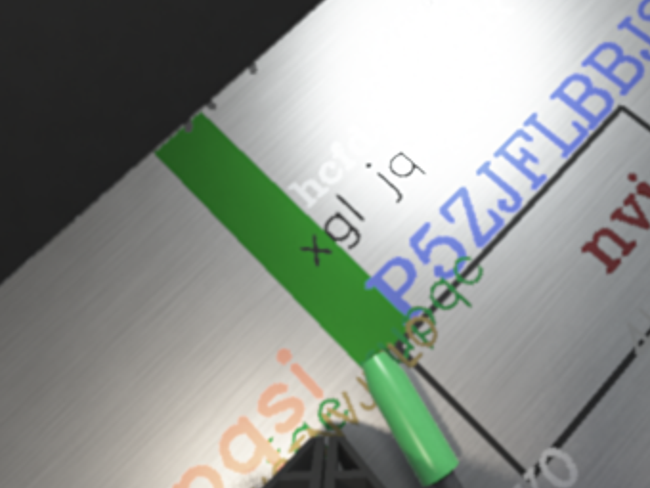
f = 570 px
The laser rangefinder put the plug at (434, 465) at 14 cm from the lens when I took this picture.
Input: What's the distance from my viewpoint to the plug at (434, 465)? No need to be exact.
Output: 14 cm
